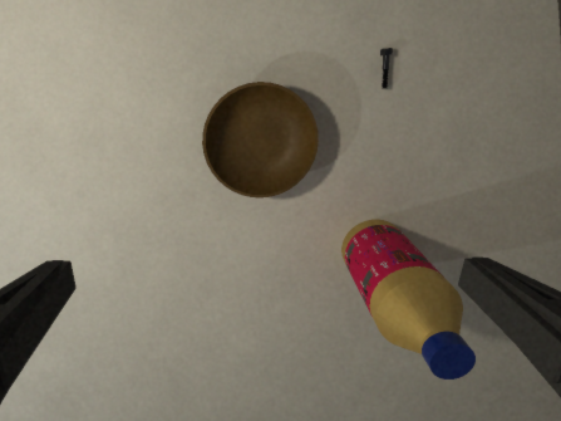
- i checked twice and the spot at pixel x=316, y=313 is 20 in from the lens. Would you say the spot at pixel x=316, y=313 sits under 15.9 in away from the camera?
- no
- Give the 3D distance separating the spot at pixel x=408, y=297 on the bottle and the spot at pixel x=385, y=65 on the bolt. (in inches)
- I get 9.1 in.
